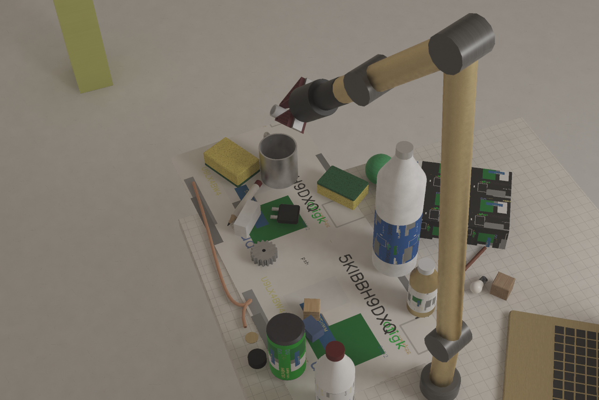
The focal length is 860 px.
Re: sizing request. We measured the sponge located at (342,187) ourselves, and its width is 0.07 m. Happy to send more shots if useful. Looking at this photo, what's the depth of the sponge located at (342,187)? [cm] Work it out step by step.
Actual size = 7.0 cm, as given
Endpoints: (335, 201), (349, 173)
Size in pixels = √((349 − 335)² + (201 − 173)²) = 31 px
Depth = focal length × actual size / size in pixels = 860 × 7.0 / 31 = 194.2 cm
